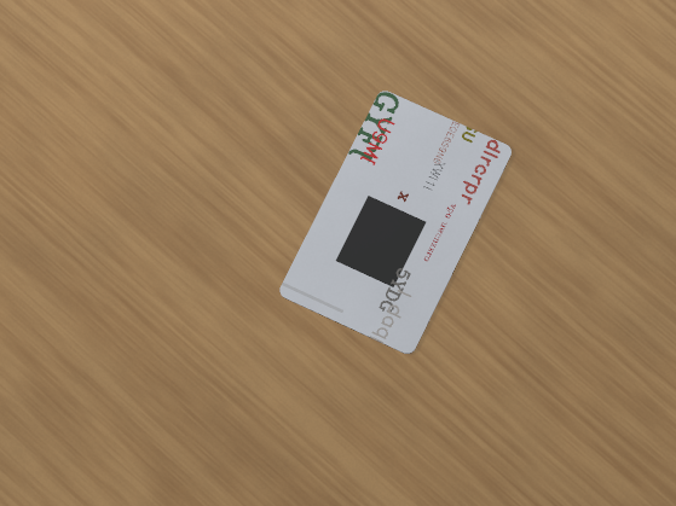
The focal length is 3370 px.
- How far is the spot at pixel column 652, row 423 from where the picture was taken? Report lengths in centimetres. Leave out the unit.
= 119.6
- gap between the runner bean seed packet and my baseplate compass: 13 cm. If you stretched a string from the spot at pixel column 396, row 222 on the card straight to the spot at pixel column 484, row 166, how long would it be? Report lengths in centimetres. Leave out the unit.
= 3.8
